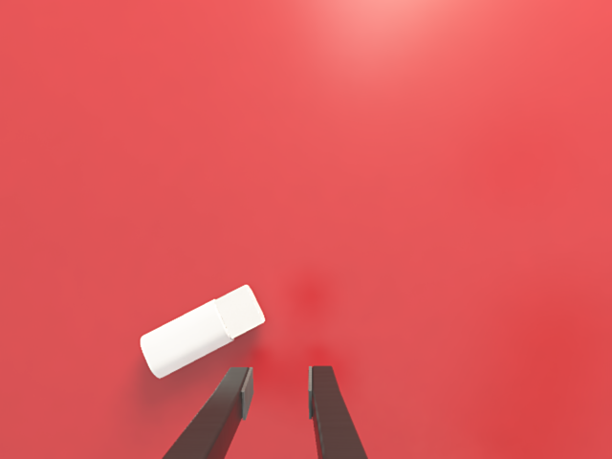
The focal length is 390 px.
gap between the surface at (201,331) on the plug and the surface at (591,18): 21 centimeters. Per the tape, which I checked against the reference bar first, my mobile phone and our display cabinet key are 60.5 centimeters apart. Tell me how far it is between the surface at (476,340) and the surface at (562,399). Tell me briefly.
Straight line: 3.7 centimeters.
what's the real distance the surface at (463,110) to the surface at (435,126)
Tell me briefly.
It comes to 1.4 centimeters.
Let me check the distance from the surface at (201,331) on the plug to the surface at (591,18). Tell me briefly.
Using the given value, 21 centimeters.
